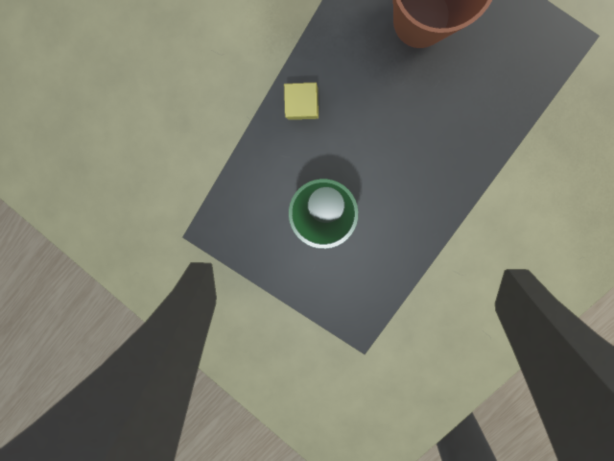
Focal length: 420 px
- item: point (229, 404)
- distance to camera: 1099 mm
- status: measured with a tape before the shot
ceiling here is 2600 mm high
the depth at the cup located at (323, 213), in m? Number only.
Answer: 0.373
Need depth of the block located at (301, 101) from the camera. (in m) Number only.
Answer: 0.336
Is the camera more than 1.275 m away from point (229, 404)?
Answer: no
